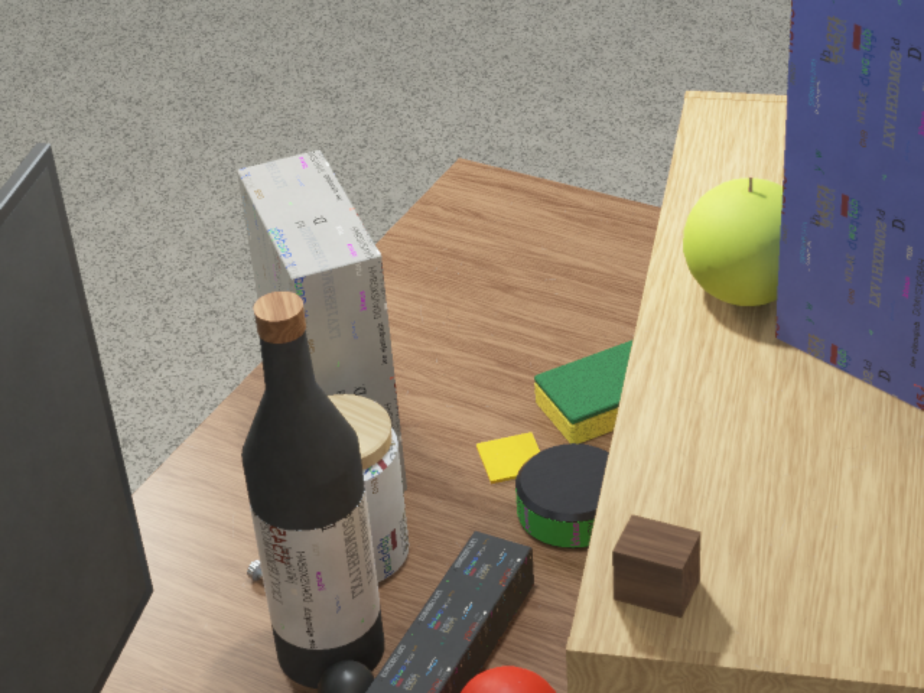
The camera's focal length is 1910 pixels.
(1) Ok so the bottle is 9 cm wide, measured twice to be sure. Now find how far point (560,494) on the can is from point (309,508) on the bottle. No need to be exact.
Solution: 31 cm
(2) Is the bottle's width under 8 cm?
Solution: no
